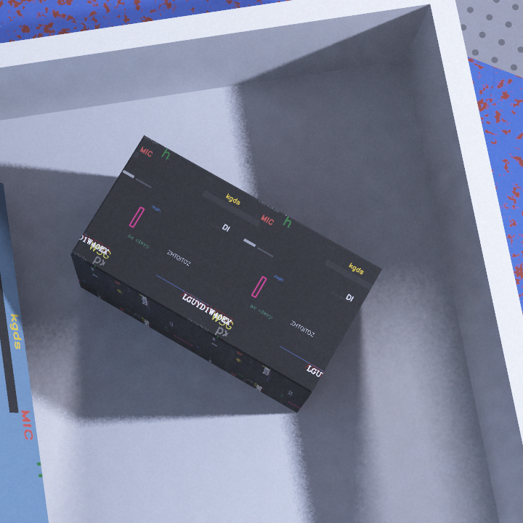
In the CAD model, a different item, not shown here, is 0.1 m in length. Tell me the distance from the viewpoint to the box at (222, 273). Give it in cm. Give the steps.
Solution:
True span ≈ 12.2 cm
Edge pixels: (101, 204), (340, 341)
Span in pixels = √((340 - 101)² + (341 - 204)²) = 275 px
Focal length ≈ 1420 px
Distance from the camera = focal length · true span / span in pixels = 1420 · 12.2 / 275 = 63.0 cm
